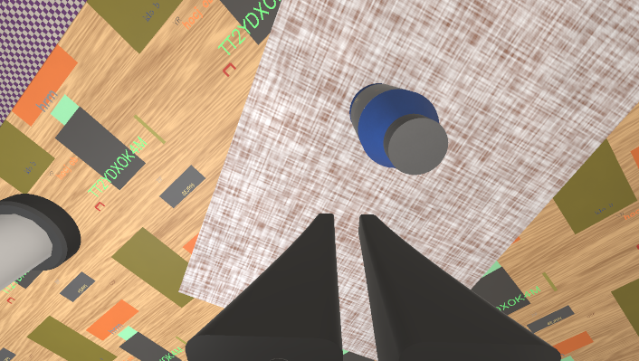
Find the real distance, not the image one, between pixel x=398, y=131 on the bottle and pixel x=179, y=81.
21.2 cm.
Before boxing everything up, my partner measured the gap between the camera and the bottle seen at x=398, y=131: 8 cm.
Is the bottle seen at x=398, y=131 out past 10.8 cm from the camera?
No.
